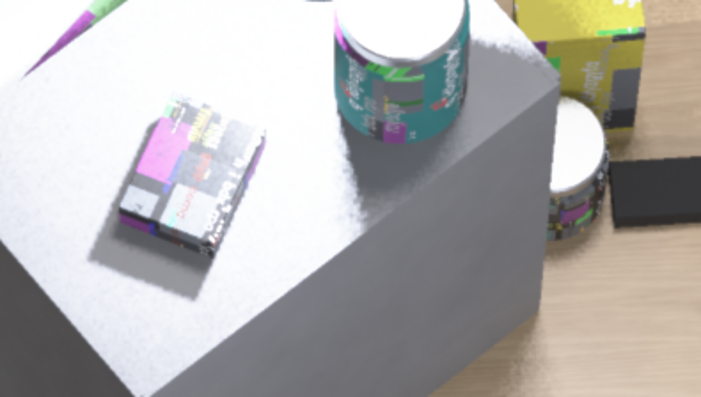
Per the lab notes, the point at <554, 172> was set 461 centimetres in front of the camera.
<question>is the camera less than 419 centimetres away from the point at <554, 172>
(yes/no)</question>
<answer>No</answer>
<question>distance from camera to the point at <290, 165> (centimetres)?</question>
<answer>419</answer>
